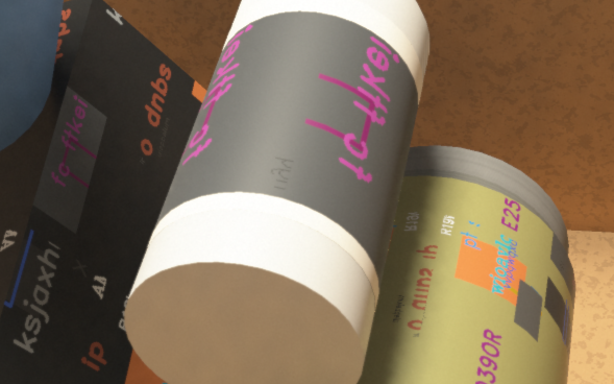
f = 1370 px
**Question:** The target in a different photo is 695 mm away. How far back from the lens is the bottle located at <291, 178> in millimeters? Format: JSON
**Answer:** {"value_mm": 303}

